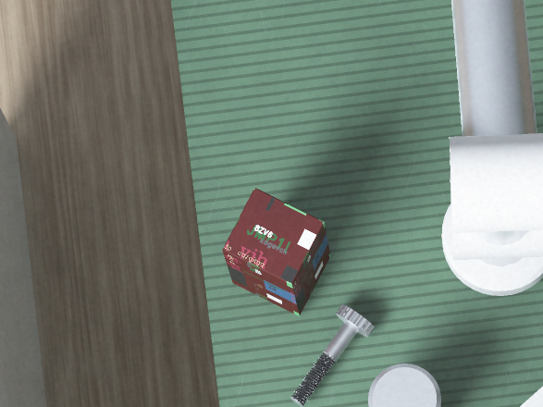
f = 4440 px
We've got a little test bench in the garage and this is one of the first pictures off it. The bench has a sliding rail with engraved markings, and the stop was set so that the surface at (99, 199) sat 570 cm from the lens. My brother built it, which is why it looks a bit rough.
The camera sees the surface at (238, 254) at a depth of 466 cm.
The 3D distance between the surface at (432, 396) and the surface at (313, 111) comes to 39 cm.
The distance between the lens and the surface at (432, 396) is 468 cm.
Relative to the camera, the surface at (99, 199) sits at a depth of 570 cm.
